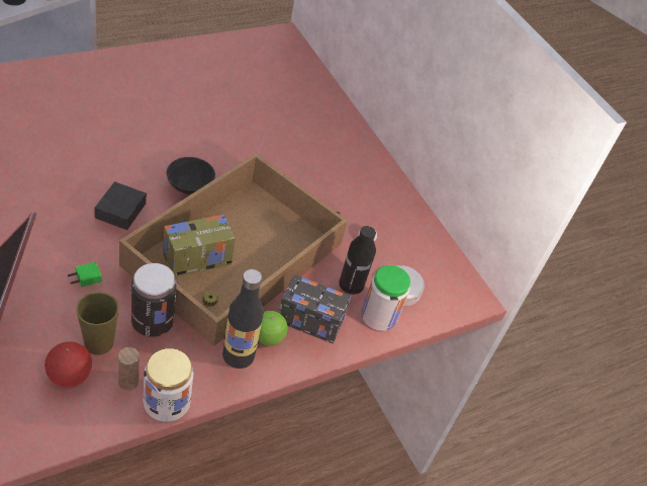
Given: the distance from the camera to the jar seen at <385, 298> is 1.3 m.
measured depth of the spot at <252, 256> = 1.4 m
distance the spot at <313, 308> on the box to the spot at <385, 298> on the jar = 0.1 m
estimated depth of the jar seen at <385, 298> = 1.3 m
